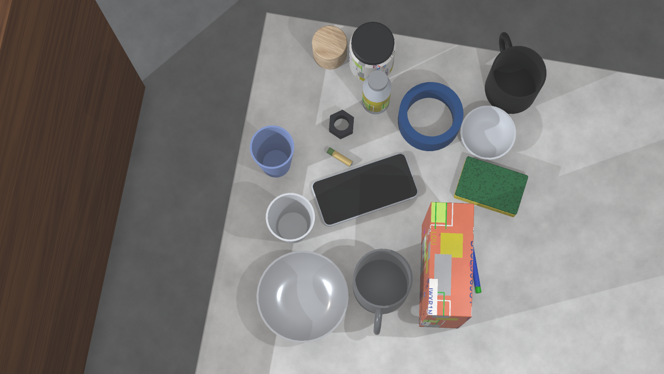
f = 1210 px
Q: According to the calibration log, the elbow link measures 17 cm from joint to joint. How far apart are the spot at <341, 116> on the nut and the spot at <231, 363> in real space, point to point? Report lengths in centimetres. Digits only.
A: 43
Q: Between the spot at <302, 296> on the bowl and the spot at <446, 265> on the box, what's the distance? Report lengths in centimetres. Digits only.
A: 29
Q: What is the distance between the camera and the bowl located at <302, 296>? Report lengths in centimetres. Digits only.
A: 190
